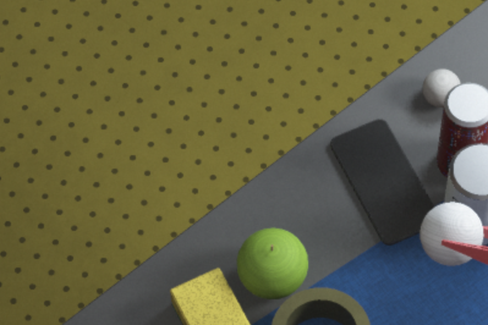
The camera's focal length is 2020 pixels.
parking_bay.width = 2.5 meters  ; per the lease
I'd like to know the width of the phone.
Roughly 0.07 meters.

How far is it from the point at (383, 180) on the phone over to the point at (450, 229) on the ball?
About 0.29 meters.

